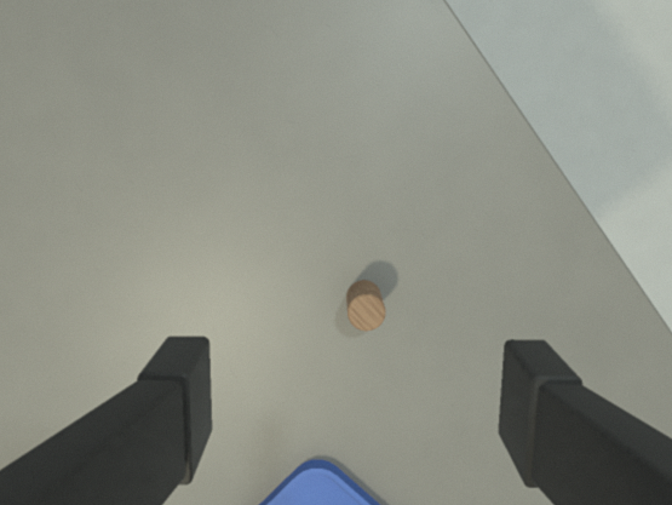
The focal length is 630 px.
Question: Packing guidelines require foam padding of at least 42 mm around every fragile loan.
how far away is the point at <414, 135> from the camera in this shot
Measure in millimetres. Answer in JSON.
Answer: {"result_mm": 460}

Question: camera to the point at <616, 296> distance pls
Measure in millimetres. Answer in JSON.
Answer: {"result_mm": 483}

